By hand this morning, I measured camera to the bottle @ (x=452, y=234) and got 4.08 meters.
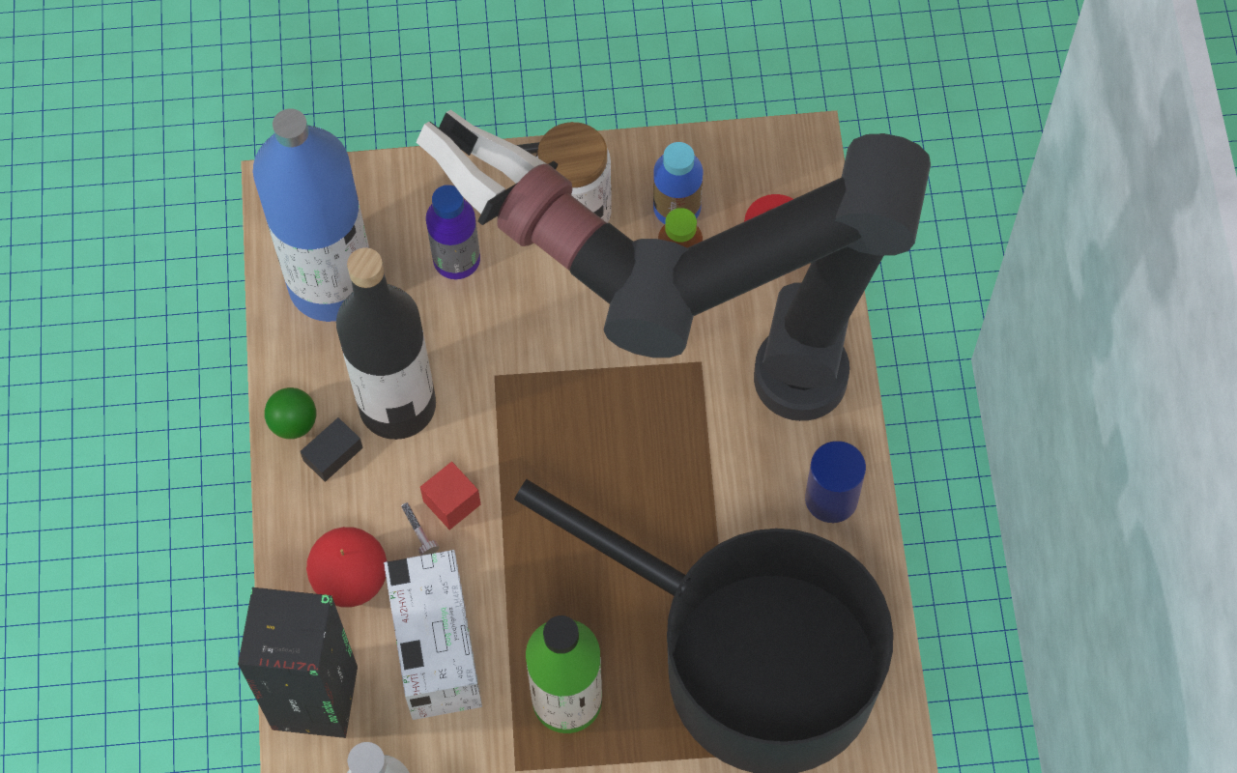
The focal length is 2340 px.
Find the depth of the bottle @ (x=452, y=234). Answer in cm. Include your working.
Distance from the camera = 408.0 cm (as stated)
There's nothing to calculate: the depth is 408.0 cm.
